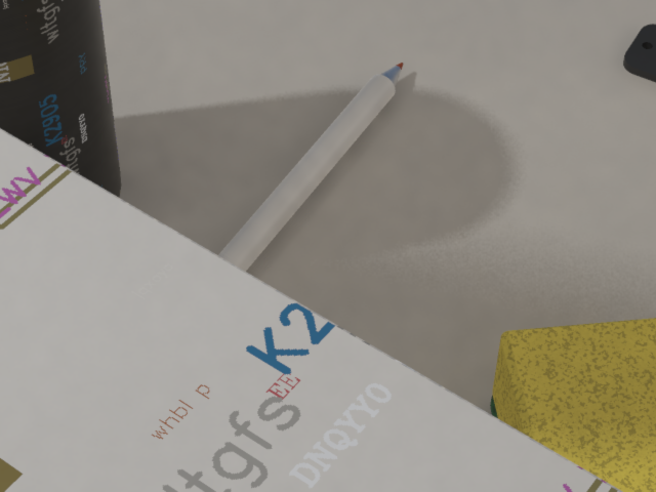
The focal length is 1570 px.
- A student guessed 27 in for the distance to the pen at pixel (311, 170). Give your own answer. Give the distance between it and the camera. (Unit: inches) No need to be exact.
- 21 in
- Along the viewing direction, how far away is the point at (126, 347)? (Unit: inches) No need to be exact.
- 9 in
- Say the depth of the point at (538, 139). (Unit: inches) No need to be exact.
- 22 in
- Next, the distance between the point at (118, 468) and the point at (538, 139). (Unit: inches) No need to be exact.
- 14 in
